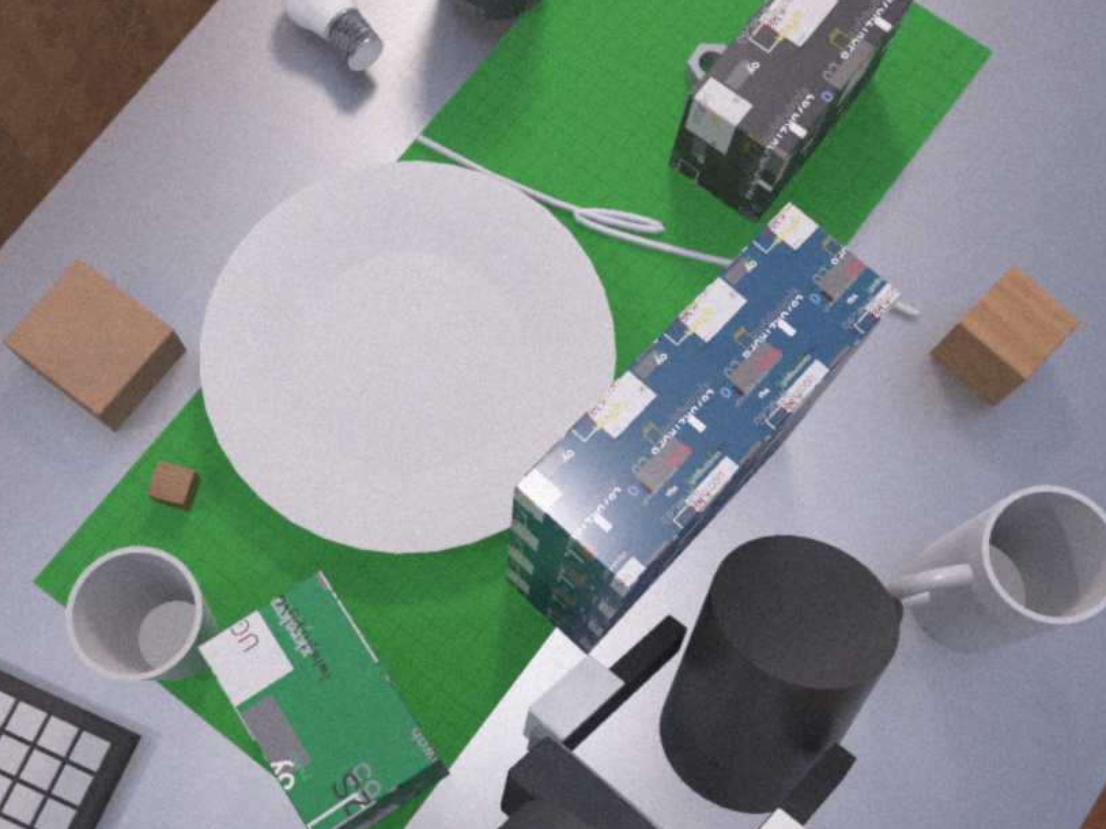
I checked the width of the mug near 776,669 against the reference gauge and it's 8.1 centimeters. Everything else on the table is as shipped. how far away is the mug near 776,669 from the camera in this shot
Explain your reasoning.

Real size = 8.1 cm (your figure)
Edge pixels: (694, 627), (852, 721)
Size in the image = sqrt((852 - 694)^2 + (721 - 627)^2) = 184 px
Focal length: about 1260 px
Distance from the camera = focal length * real size / size in the image = 1260 * 8.1 / 184 = 55.5 cm
